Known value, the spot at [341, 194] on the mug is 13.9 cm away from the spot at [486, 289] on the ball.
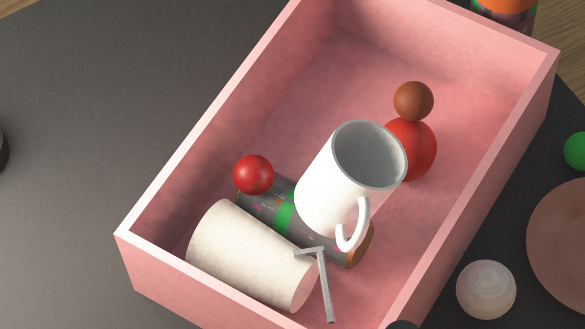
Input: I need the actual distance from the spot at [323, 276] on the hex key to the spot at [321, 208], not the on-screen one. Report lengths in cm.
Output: Approximately 5.3 cm
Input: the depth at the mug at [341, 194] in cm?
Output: Approximately 92.9 cm
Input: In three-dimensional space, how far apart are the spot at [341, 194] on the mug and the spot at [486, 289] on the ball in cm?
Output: 13.9 cm
